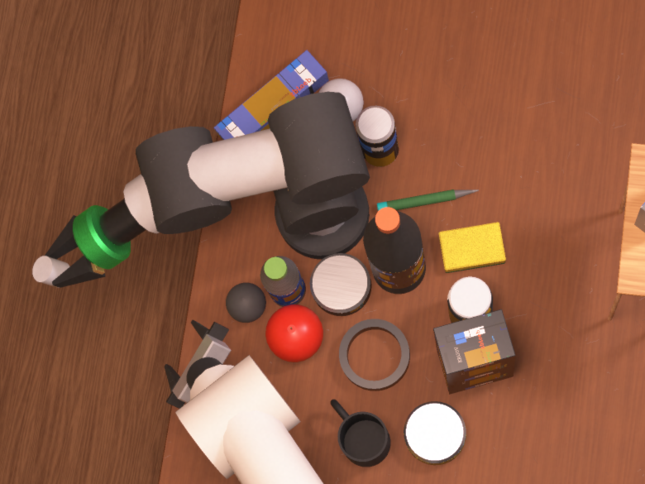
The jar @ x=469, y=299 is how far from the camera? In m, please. 2.34 meters.
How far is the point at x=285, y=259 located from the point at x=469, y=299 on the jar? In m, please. 0.25 meters.
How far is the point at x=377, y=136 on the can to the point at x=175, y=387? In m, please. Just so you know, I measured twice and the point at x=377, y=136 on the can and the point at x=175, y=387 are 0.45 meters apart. 0.45 meters.
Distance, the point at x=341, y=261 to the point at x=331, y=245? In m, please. 0.03 meters.
